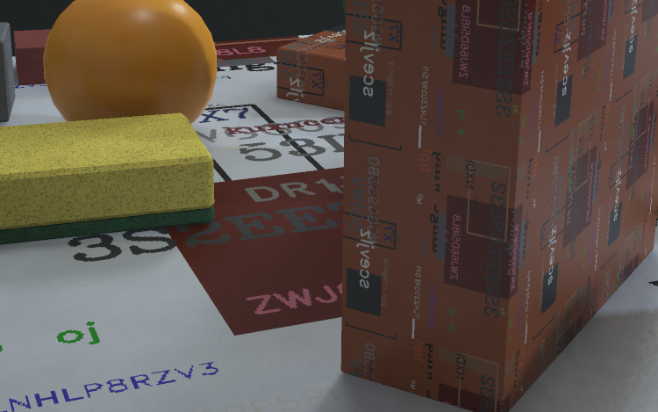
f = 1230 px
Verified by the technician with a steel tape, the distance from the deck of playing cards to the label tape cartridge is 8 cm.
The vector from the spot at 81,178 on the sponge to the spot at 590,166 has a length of 21.1 cm.
